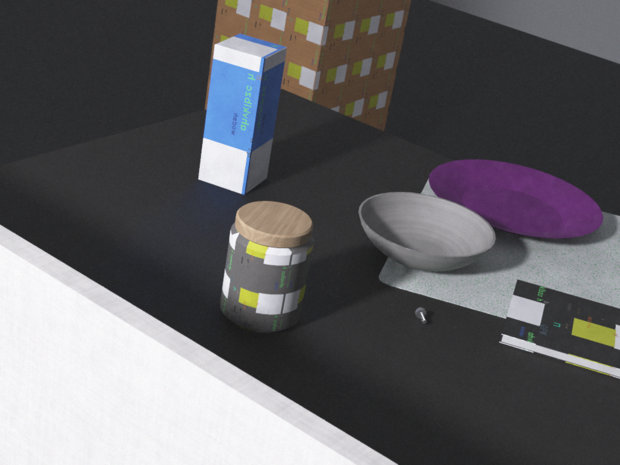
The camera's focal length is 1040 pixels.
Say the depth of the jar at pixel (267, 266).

approximately 104.6 cm

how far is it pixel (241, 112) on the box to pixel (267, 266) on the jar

approximately 34.8 cm

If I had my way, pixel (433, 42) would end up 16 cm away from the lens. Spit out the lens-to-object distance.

approximately 563.7 cm

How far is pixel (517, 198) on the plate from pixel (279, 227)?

approximately 56.7 cm

